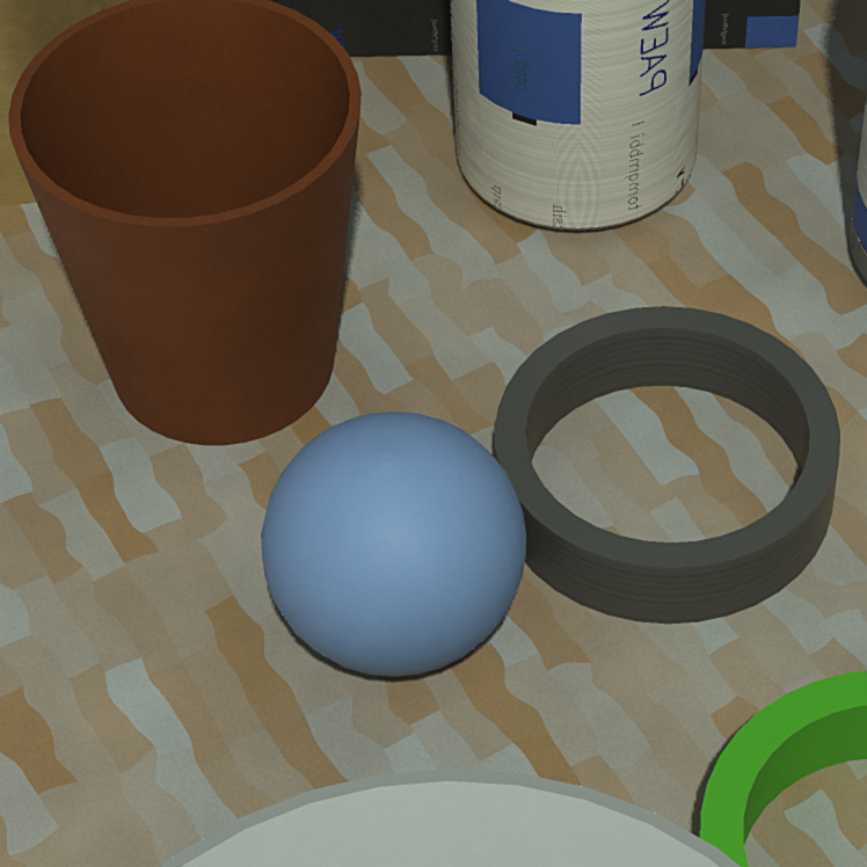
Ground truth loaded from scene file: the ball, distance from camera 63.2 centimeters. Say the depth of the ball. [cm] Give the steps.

Distance from the camera = 63.2 cm (your figure)
Answer: 63.2 cm
